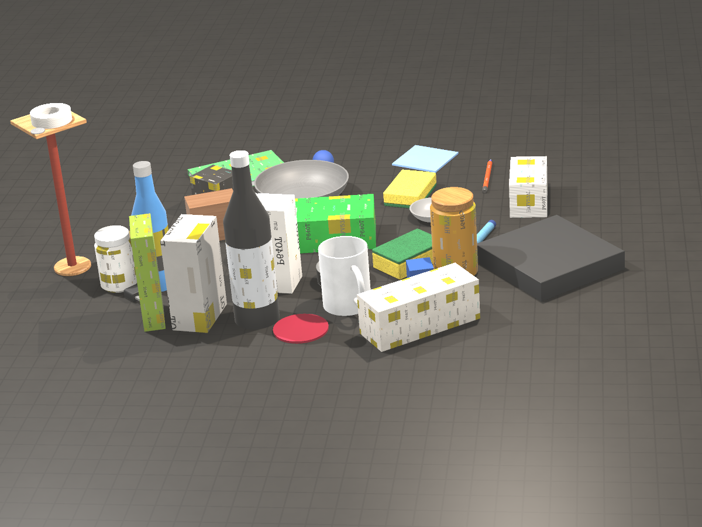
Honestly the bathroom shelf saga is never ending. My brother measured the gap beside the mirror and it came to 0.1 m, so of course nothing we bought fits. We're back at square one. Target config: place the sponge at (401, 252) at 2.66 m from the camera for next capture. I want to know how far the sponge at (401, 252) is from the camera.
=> 2.87 m.
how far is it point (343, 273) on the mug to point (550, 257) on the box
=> 0.37 m.
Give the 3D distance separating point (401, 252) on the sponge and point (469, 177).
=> 0.4 m.
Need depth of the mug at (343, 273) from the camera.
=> 2.72 m.
